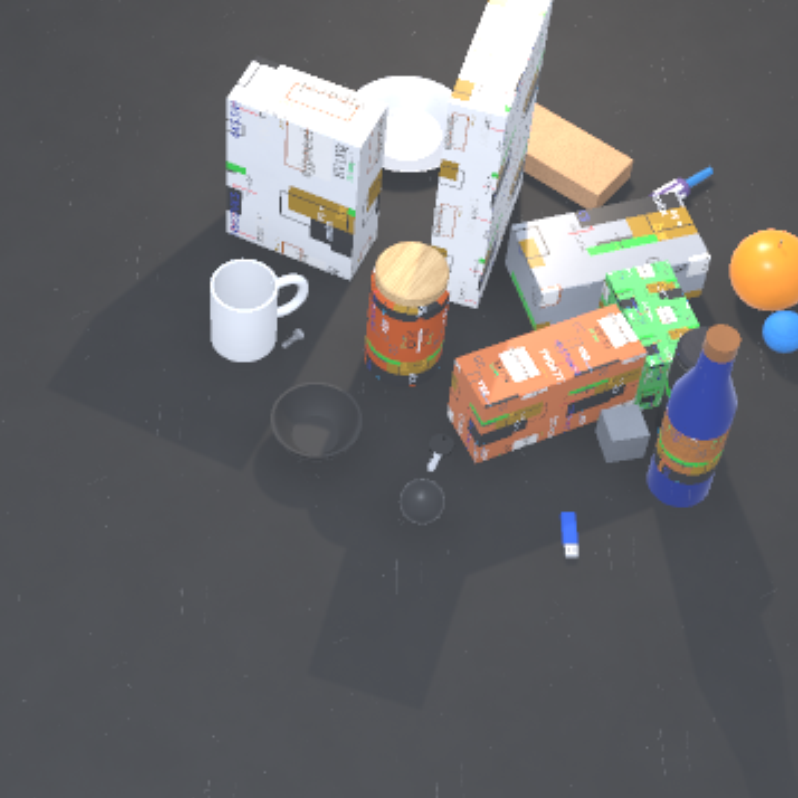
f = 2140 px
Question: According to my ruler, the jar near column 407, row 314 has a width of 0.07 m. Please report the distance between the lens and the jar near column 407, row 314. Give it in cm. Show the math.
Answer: True span = 7.0 cm (given)
Opposite edges: (369, 309), (445, 318)
Apparent span = √((445 − 369)² + (318 − 309)²) = 77 px
Depth = focal length × true span ÷ apparent span = 2140 × 7.0 ÷ 77 = 194.5 cm
